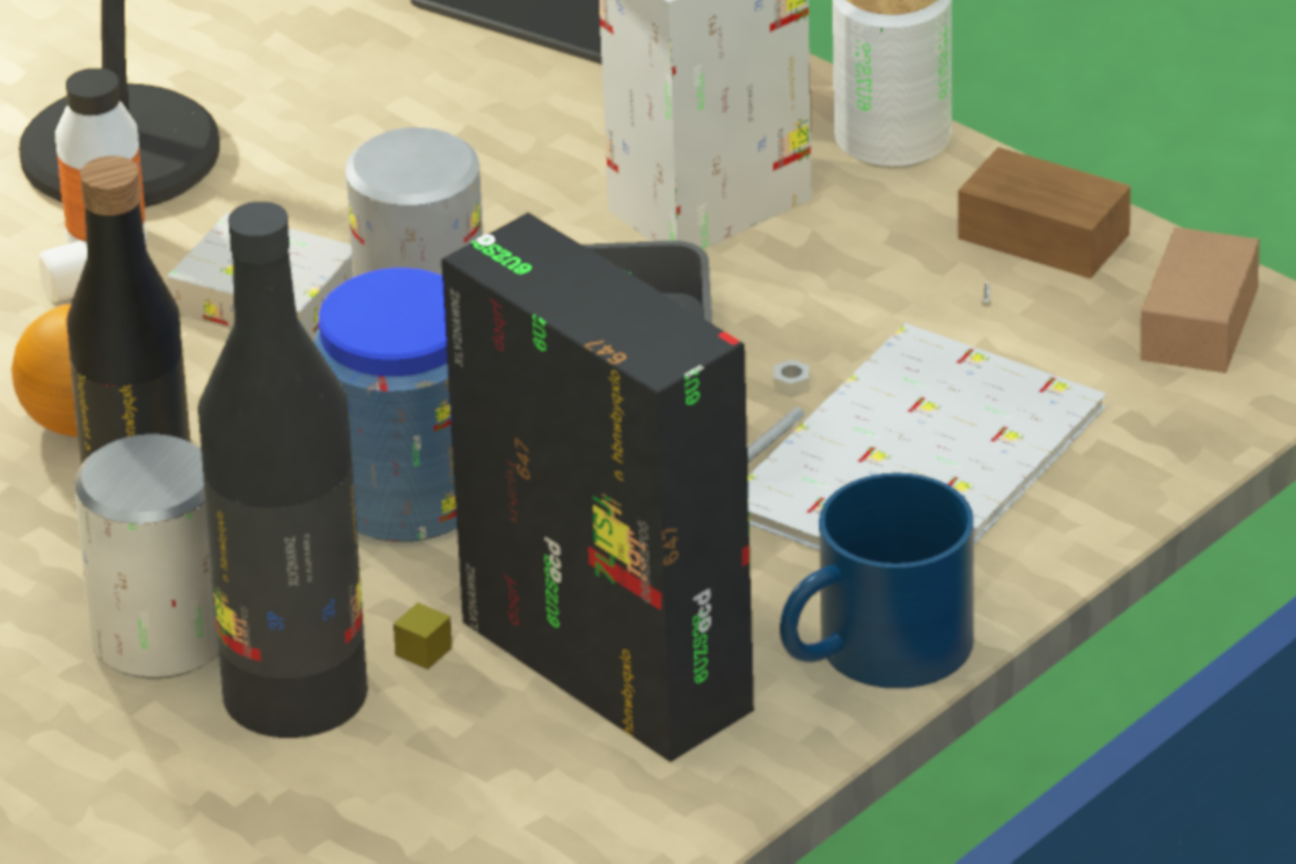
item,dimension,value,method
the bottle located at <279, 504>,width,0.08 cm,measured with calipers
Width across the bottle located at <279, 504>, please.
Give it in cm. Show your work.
0.08 cm can't be right, so I'll go by the picture.
Distance from the camera: about 318.0 cm
Endpoints: (202, 475), (351, 464)
Apparent size = sqrt((351 - 202)^2 + (475 - 464)^2) = 149 px
Focal length: about 6320 px
Physical size = distance from the camera * apparent size / focal length = 318.0 * 149 / 6320 = 7.5 cm
